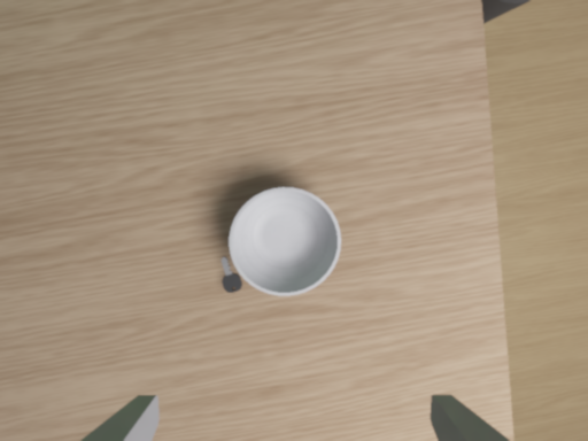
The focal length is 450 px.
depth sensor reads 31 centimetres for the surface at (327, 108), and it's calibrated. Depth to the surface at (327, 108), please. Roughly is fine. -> 31 centimetres
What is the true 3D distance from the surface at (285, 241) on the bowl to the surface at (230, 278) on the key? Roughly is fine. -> 5 centimetres
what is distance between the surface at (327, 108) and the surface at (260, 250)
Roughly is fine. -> 11 centimetres
